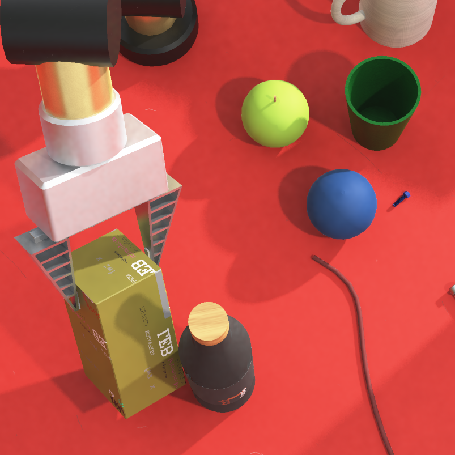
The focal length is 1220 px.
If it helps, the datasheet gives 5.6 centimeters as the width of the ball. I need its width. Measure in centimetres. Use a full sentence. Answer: Width-wise, the ball comes in at 5.6 centimeters.
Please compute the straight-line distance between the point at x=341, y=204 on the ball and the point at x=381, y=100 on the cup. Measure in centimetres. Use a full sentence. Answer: In the real scene, the point at x=341, y=204 on the ball and the point at x=381, y=100 on the cup are separated by 12.3 centimeters, point to point.
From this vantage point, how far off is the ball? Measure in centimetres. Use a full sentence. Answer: The camera is separated from the ball by 97 centimeters.
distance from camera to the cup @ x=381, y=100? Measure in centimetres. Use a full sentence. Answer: Relative to the camera, the cup @ x=381, y=100 sits at a depth of 104.5 centimeters.
